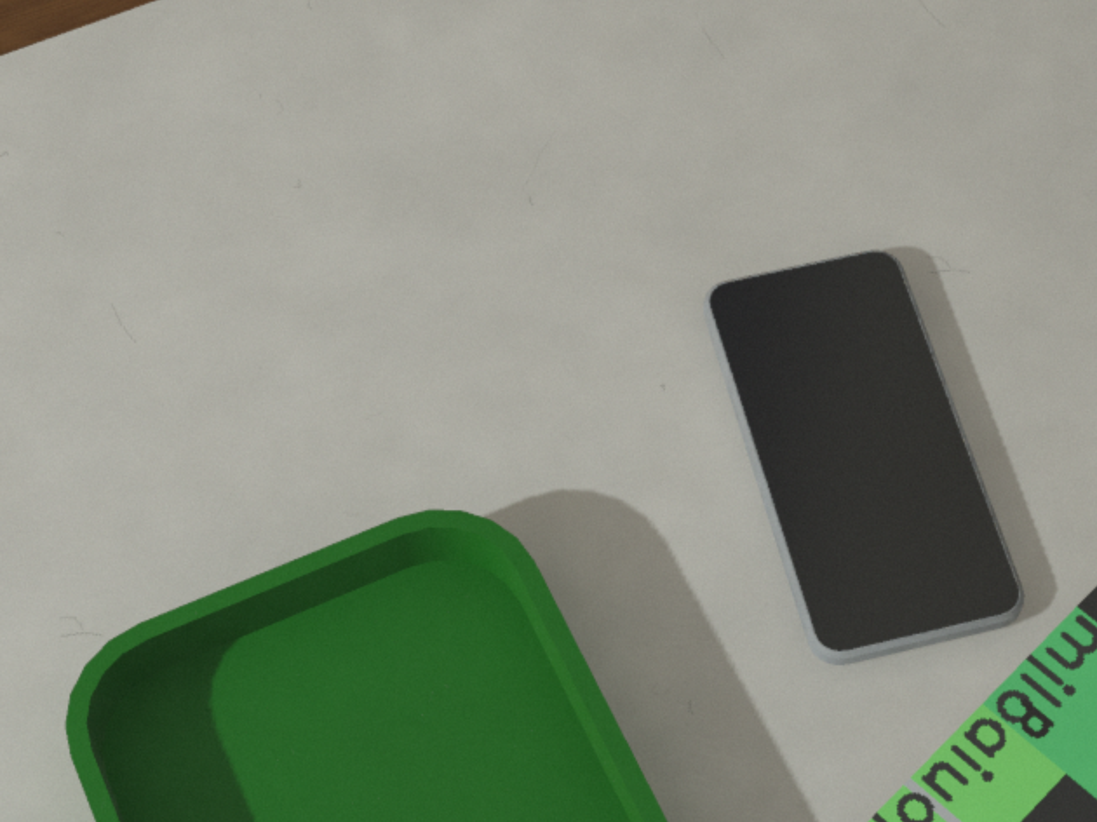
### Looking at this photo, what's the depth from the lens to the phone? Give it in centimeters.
75.9 centimetres

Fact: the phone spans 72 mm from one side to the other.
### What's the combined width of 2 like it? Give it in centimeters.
14.4 centimetres

